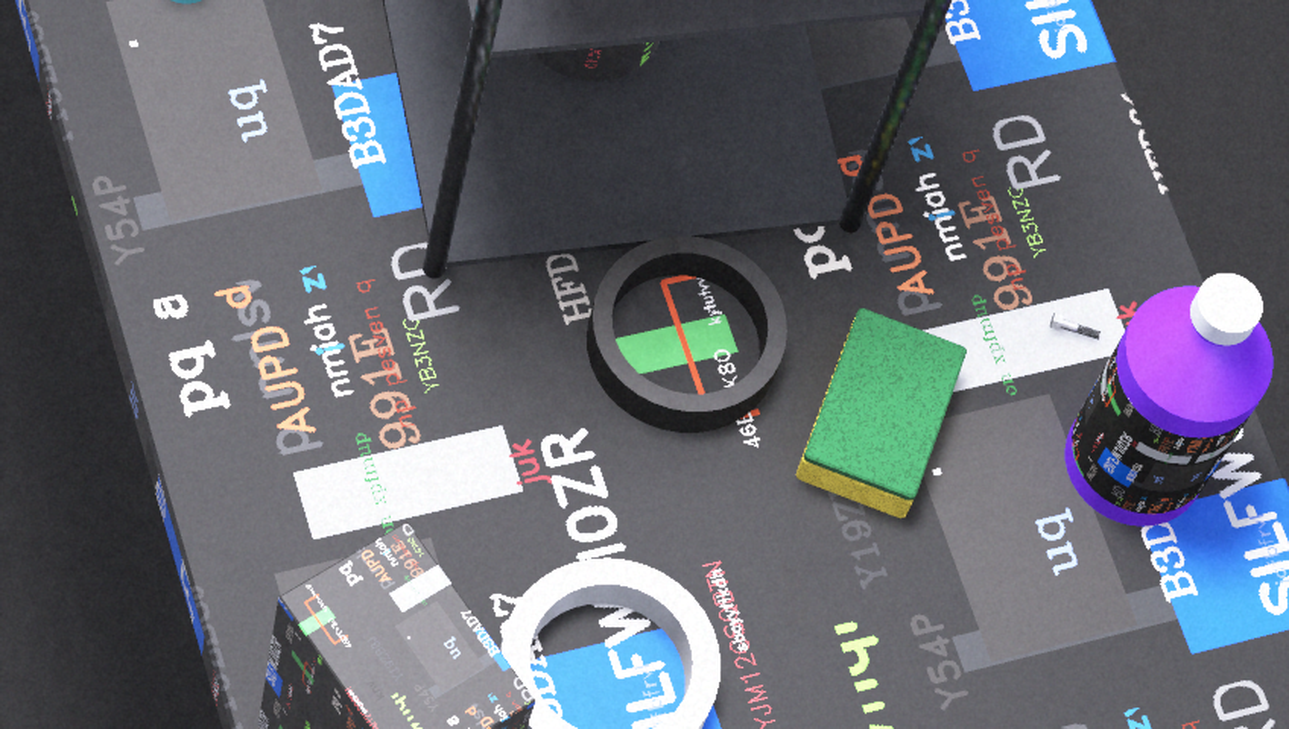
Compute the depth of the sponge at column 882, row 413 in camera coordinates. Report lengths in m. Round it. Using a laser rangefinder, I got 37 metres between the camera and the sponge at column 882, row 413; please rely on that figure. It looks closer to 1.9 metres, so I'd double-check that 37 metres.
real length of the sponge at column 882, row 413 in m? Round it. Approx. 0.1 metres
